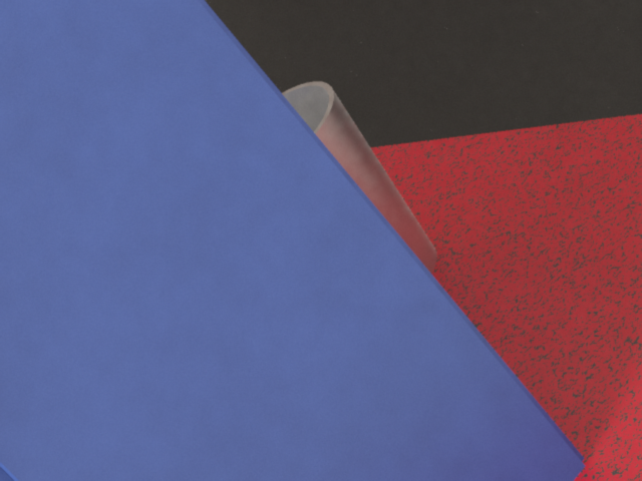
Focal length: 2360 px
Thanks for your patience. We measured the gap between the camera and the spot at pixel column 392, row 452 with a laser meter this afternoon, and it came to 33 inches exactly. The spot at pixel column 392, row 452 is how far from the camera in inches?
33 inches
